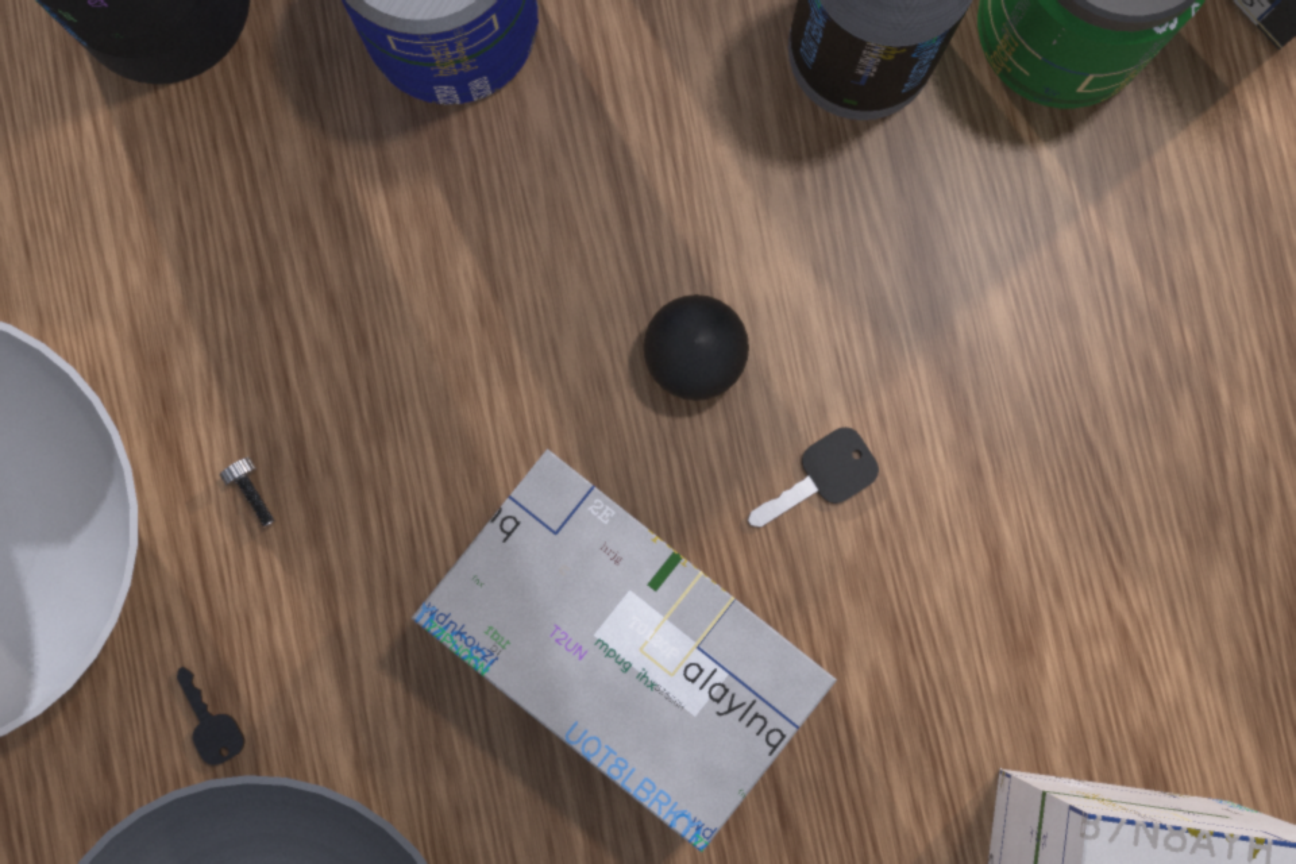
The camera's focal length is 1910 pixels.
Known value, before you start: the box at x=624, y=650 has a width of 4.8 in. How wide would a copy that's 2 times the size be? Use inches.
That comes to 9.6 in.

